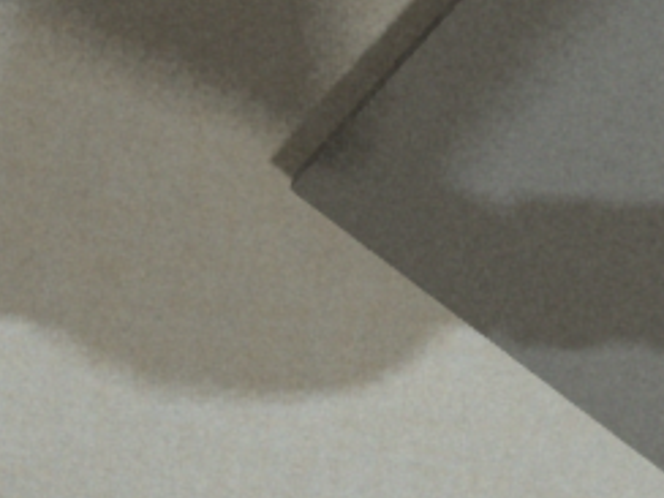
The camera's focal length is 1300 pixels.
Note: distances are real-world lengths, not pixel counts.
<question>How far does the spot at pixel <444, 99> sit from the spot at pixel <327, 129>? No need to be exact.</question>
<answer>About 1 inch.</answer>
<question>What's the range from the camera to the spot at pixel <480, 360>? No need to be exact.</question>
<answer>It's 10 inches away.</answer>
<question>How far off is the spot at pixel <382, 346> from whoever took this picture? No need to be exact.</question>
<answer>The depth is 10 inches.</answer>
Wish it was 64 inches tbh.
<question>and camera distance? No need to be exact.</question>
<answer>It's 10 inches away.</answer>
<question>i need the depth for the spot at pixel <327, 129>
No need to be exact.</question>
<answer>Somewhere near 9 inches.</answer>
